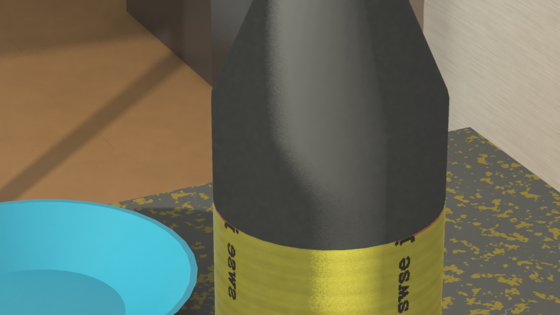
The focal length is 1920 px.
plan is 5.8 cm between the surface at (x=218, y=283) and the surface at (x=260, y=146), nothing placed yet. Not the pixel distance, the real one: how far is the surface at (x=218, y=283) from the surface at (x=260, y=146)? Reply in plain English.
It comes to 6.4 cm.
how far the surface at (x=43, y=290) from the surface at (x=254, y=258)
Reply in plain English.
Around 28.1 cm.
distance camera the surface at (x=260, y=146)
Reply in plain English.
The depth is 58.5 cm.
